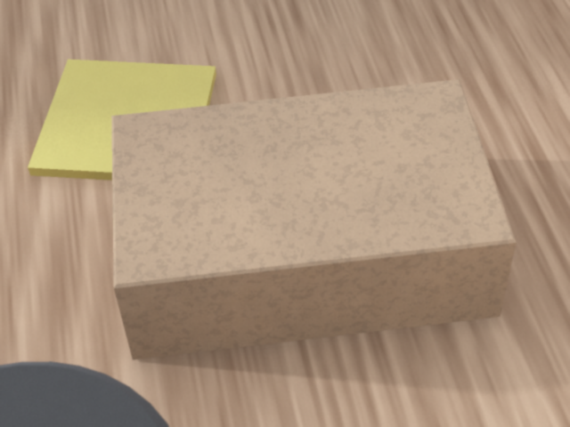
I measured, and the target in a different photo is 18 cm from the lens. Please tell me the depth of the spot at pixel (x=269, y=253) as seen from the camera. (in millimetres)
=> Depth: 293 mm.
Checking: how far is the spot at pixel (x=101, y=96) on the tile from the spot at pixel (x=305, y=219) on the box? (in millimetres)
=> The distance is about 124 mm.
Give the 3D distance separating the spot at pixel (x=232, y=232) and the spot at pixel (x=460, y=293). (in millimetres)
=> About 71 mm.
